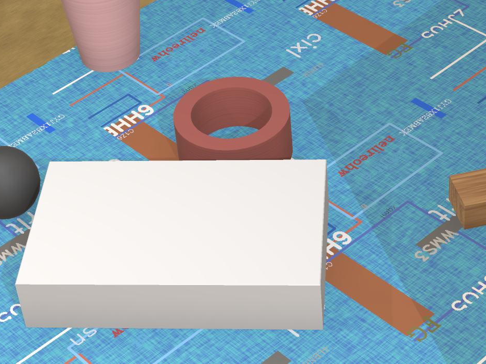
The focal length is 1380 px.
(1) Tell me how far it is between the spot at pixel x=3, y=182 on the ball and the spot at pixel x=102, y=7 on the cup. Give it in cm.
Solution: 23.2 cm
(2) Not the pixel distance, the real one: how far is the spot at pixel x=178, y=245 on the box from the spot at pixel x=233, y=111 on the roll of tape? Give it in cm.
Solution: 22.4 cm
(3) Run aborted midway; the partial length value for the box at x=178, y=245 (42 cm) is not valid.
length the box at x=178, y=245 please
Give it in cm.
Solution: 25.1 cm
